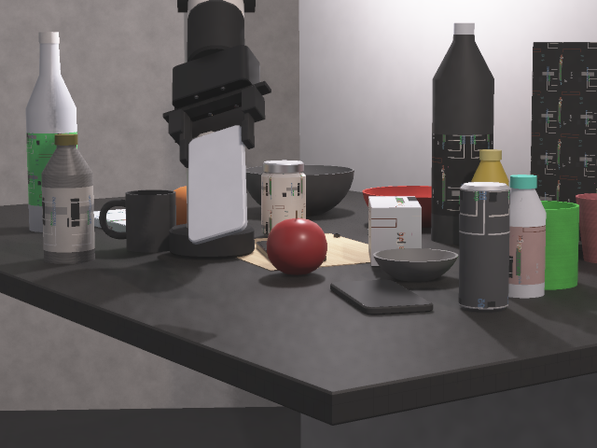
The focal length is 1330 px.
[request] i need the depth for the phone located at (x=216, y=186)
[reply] 1.46 m
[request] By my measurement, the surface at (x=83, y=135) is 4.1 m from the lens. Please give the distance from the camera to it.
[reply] 4.1 m
